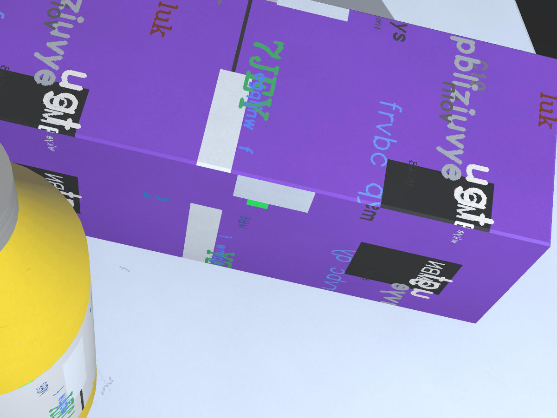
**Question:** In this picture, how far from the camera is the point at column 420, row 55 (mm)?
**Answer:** 308 millimetres

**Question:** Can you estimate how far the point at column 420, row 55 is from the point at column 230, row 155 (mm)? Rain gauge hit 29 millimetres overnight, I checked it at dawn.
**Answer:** 71 millimetres

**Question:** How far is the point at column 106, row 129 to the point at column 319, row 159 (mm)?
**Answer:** 61 millimetres

